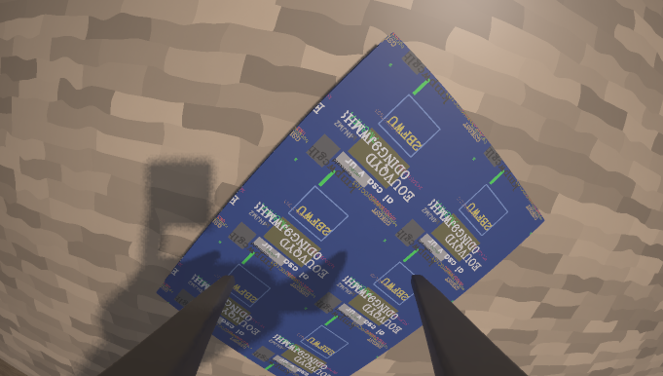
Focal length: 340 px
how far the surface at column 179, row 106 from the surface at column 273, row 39 6.1 cm
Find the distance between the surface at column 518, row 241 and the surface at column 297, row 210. 12.6 cm
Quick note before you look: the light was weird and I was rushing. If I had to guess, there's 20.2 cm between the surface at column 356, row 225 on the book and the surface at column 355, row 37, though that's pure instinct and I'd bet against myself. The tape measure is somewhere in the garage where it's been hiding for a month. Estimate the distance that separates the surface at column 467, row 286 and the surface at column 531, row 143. 9.2 cm
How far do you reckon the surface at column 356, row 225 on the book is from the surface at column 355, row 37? 9.4 cm
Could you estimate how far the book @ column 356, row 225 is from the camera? 17.2 cm
